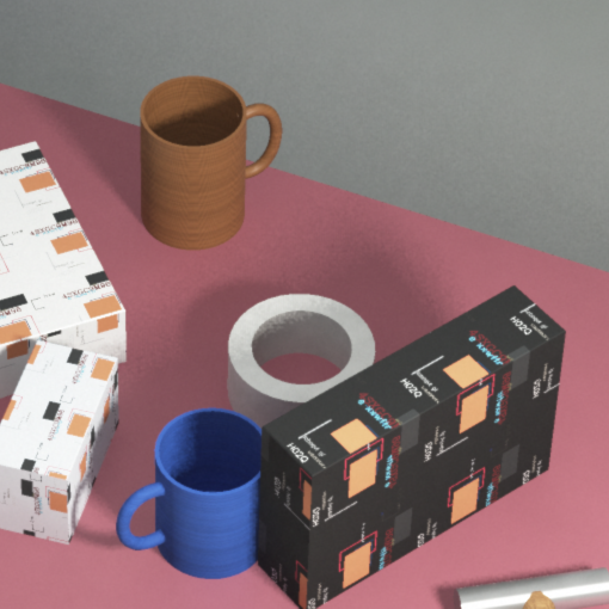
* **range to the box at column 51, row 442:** 2.3 m.
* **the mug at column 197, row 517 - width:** 0.09 m.
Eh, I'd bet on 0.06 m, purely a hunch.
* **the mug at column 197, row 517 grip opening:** 0.09 m.
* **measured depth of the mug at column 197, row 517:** 2.26 m.
